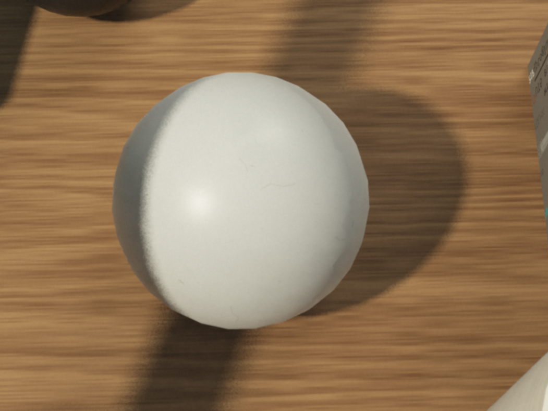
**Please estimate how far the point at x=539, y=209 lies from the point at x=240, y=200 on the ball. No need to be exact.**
11 centimetres

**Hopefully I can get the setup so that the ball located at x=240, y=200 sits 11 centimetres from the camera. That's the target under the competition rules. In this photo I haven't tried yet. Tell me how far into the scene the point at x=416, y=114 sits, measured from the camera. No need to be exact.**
30 centimetres

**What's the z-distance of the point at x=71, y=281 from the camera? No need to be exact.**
28 centimetres

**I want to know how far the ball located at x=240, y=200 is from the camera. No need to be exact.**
22 centimetres

